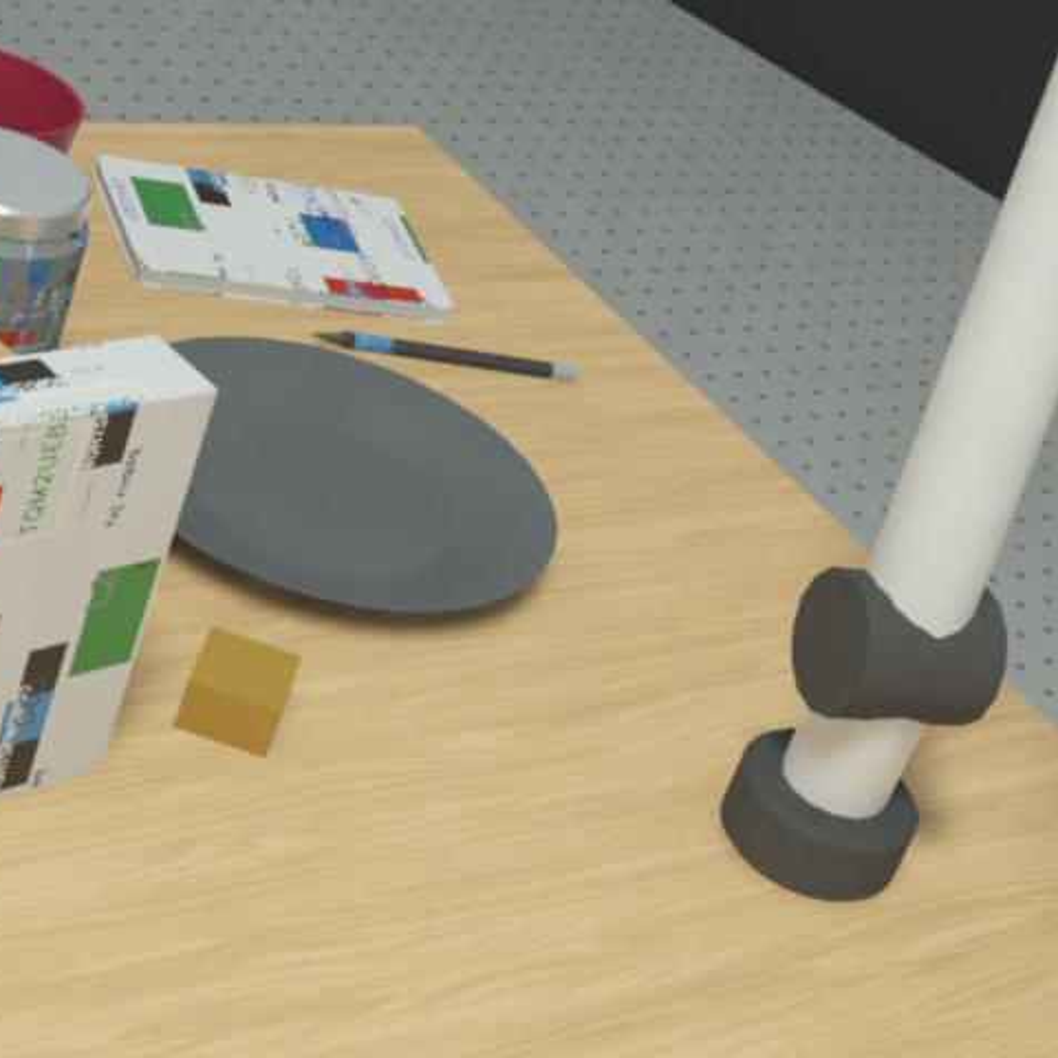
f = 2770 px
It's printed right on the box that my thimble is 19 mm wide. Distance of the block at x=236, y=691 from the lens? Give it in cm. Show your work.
True span ≈ 3.9 cm
Endpoints: (190, 675), (283, 707)
Span in pixels = √((283 - 190)² + (707 - 675)²) = 98 px
Depth = focal length × true span / span in pixels = 2770 × 3.9 / 98 = 110.2 cm
